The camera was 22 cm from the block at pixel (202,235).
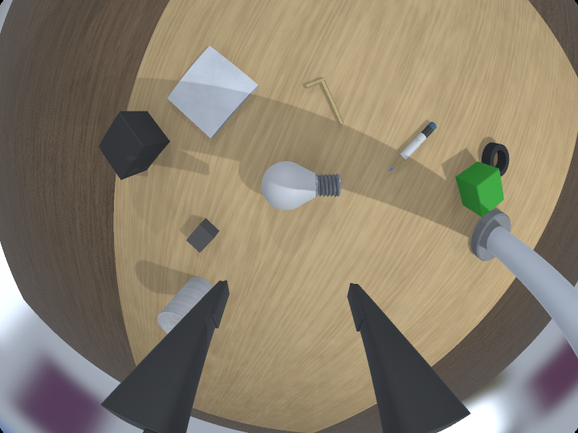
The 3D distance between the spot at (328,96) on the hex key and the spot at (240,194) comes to 12.6 cm.
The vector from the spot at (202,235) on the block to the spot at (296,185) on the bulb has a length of 11.6 cm.
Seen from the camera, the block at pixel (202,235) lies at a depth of 22 cm.
